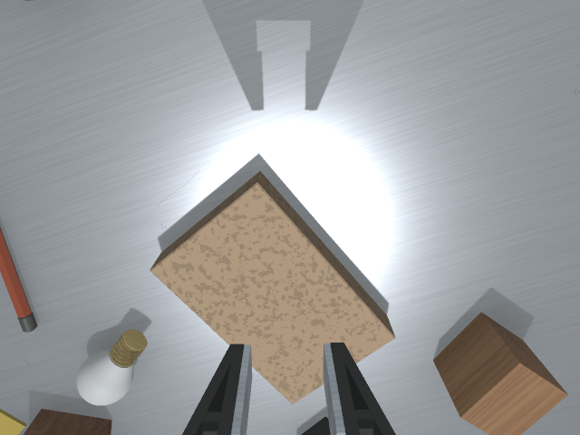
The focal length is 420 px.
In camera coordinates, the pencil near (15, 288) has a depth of 10.3 inches.
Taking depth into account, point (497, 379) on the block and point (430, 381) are 2.6 inches apart.
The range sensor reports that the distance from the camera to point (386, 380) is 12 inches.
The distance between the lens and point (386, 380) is 12 inches.
